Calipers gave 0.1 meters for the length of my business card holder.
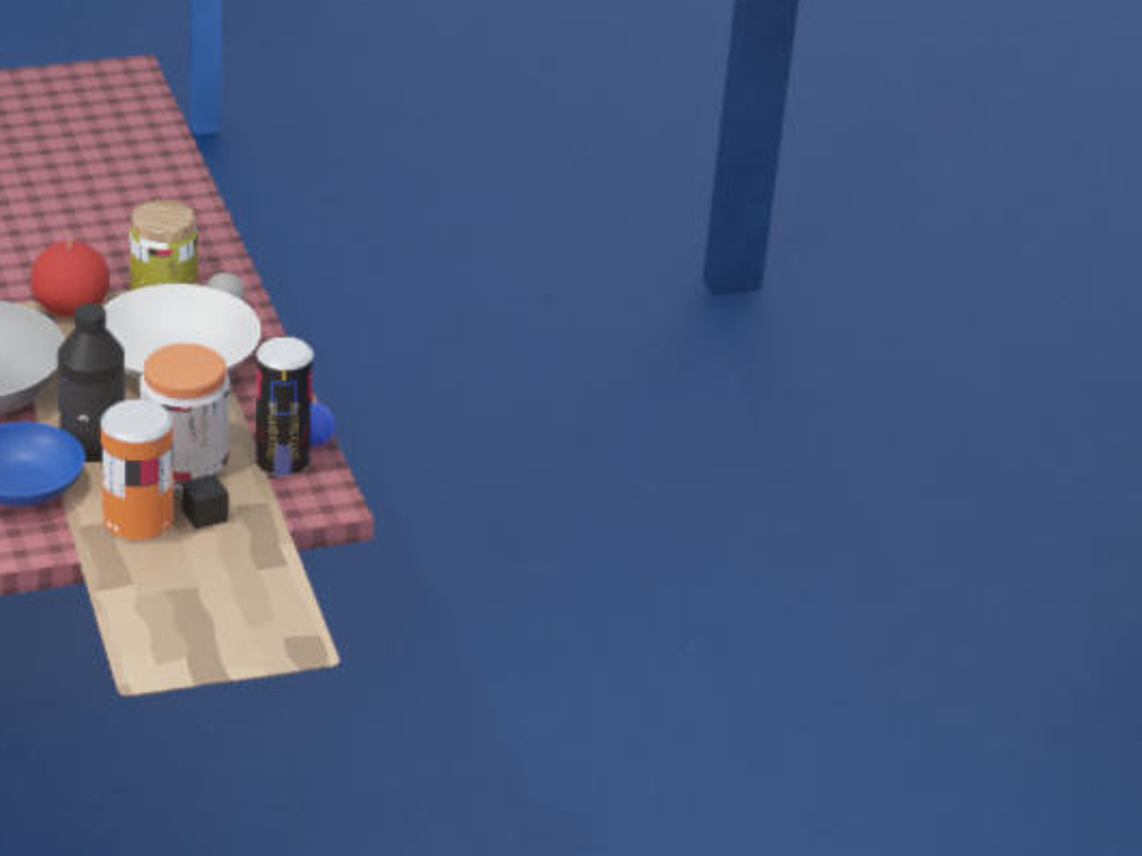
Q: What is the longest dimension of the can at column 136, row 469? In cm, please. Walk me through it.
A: Depth: about 282.8 cm
Opposite edges: (136, 401), (136, 540)
Apparent size = 540 - 401 = 139 px
Focal length: about 3020 px
Actual size = depth * apparent size / focal length = 282.8 * 139 / 3020 = 13.0 cm
